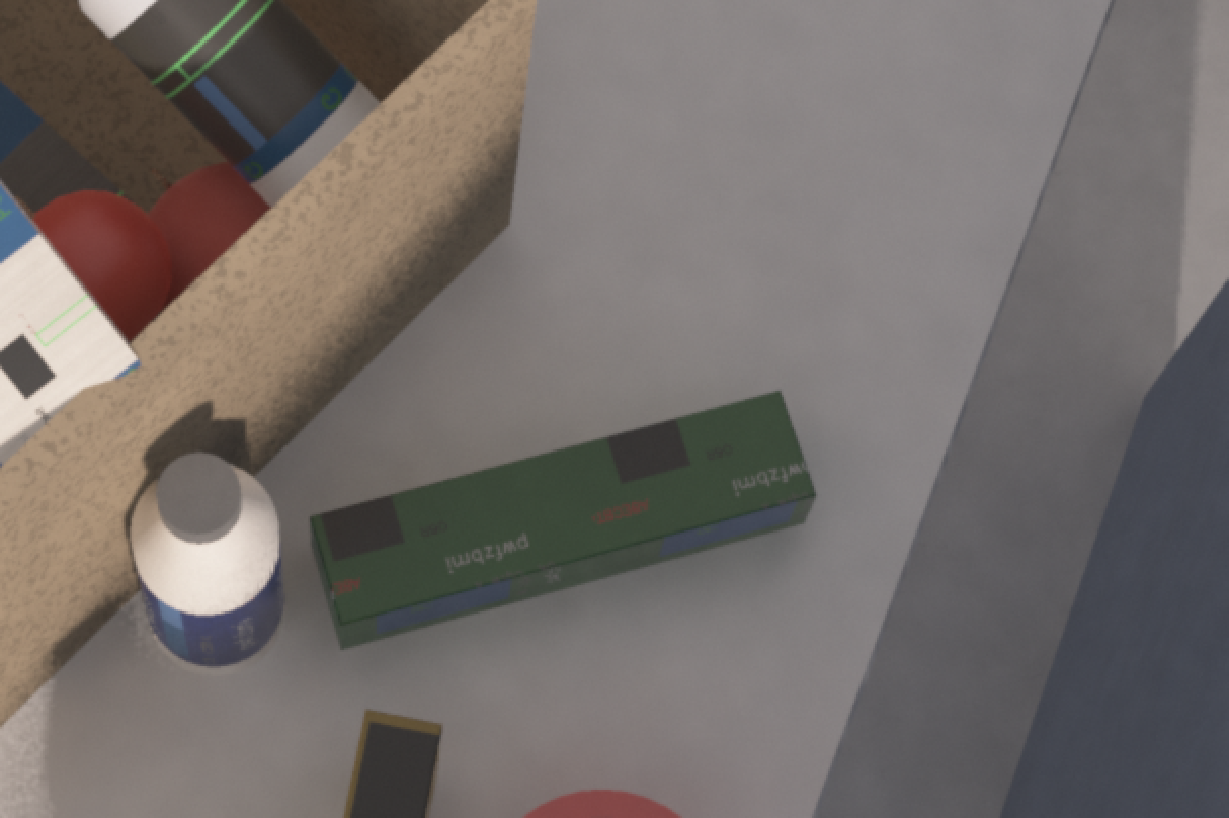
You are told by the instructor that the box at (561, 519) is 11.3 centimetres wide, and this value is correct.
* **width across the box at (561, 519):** 11.3 centimetres.
